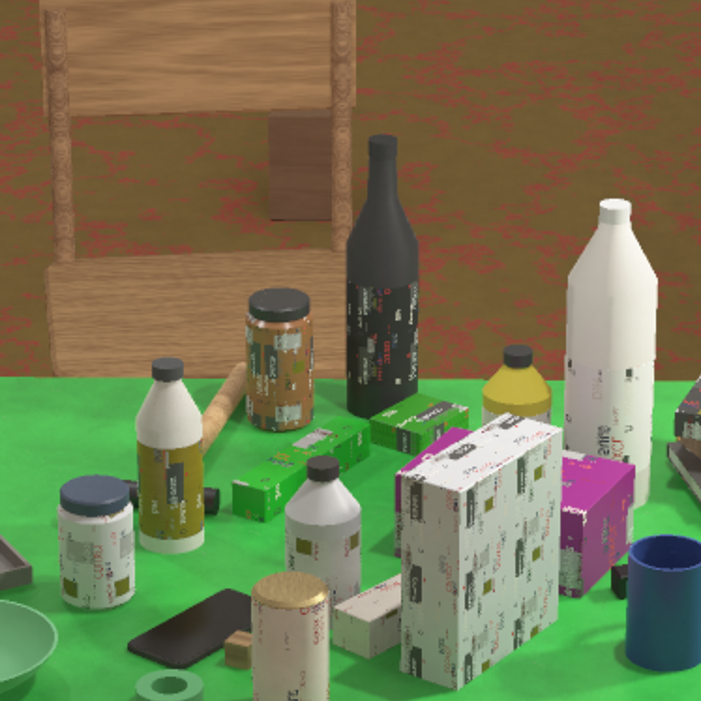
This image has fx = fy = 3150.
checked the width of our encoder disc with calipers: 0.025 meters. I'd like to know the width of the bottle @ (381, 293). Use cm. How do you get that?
Distance from the camera ≈ 327.7 cm
Edge pixels: (347, 277), (417, 277)
Size in pixels = 417 - 347 = 70 px
True size = distance from the camera * size in pixels / focal length = 327.7 * 70 / 3150 = 7.3 cm
